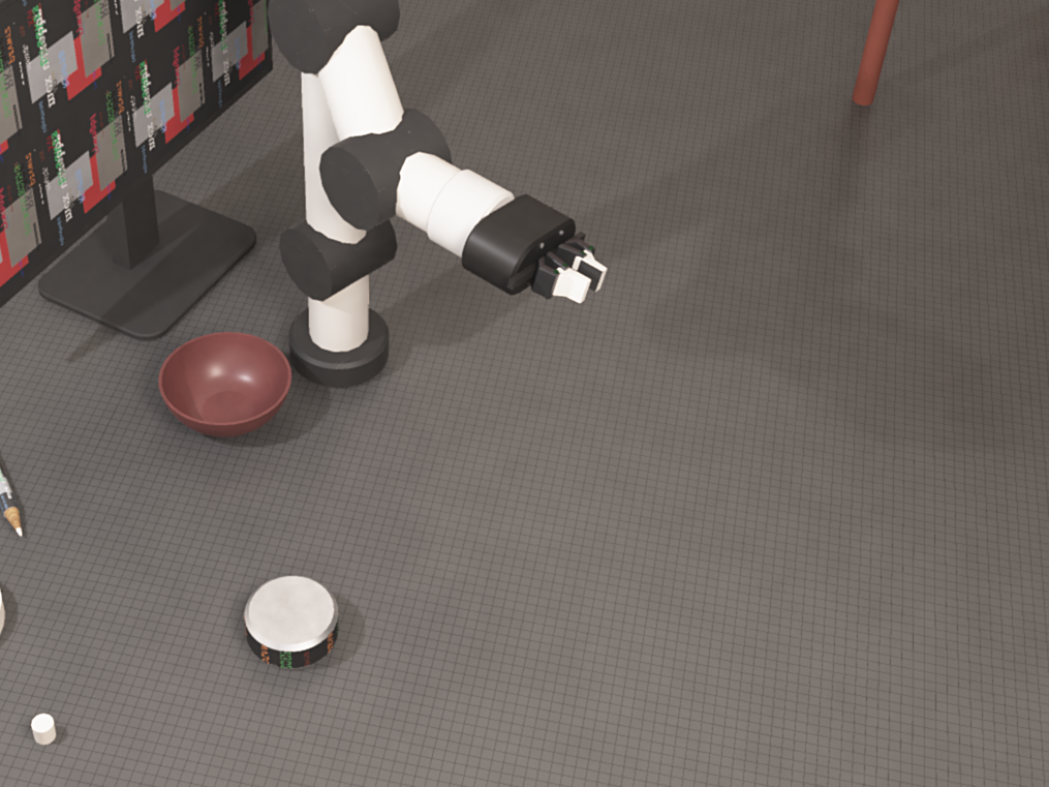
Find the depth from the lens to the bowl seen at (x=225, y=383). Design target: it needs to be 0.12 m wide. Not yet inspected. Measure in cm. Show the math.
Physical size ≈ 13.4 cm
Opposite edges: (159, 384), (289, 384)
Size in the image = 289 − 159 = 130 px
Focal length ≈ 1660 px
Depth = focal length × physical size / size in the image = 1660 × 13.4 / 130 = 171.1 cm
